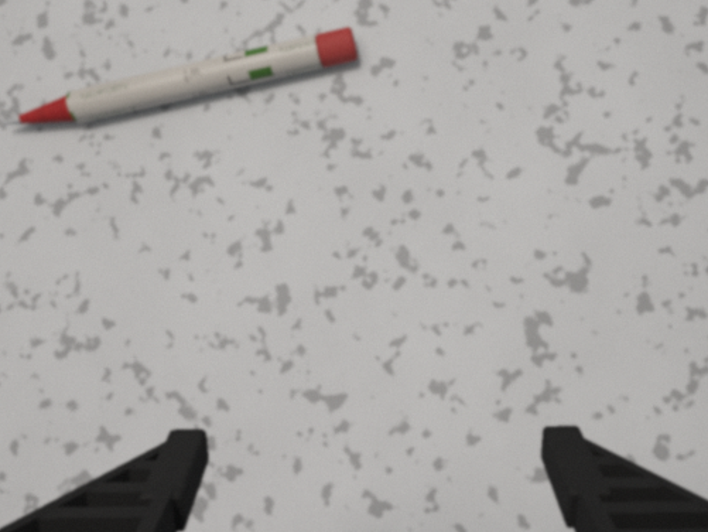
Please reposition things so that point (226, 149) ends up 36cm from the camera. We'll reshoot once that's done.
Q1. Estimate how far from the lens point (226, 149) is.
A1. about 30.2cm

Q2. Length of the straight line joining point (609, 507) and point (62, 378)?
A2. about 23.8cm

